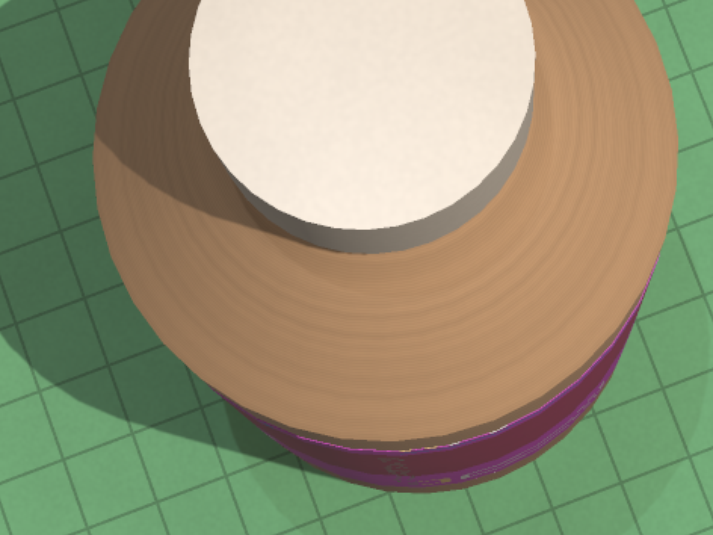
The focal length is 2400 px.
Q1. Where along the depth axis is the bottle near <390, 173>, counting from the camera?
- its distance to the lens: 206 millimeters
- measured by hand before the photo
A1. Depth: 206 millimeters.

